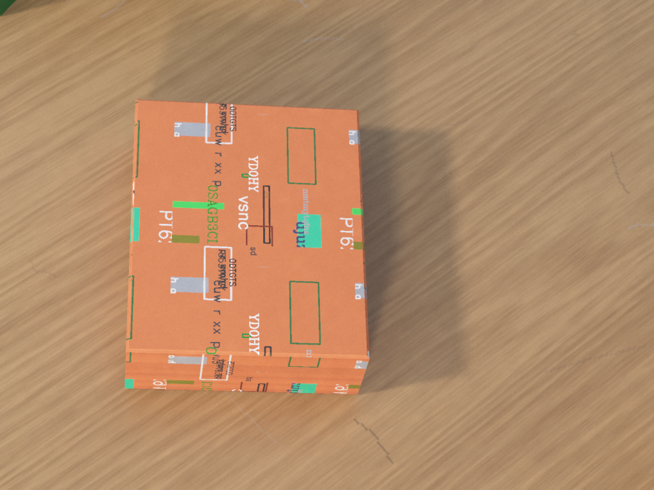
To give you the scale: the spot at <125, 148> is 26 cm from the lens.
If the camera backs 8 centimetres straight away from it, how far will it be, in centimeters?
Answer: 34 centimetres
